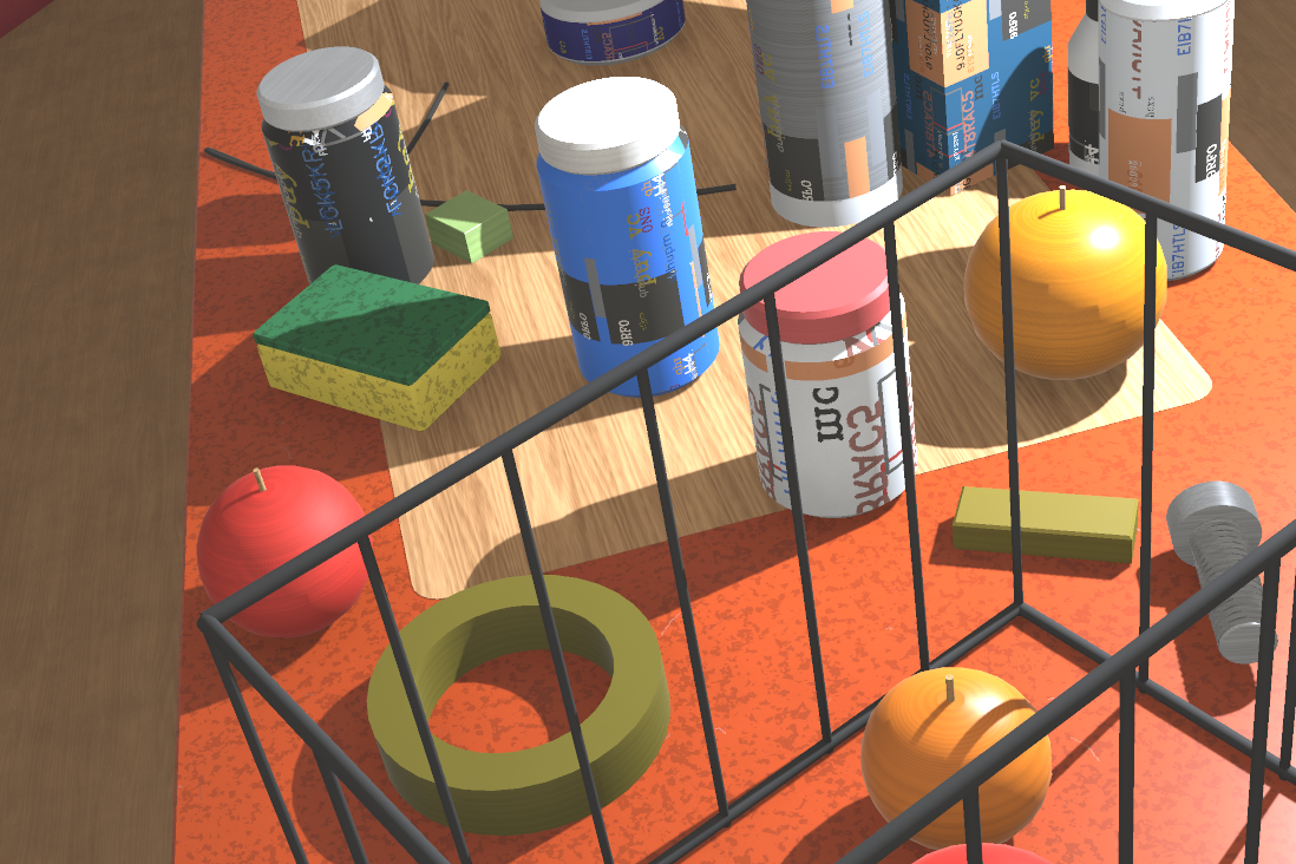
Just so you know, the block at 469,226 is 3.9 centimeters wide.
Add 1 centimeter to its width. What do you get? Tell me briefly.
Going by the figure you gave, it's 4.9 centimeters.
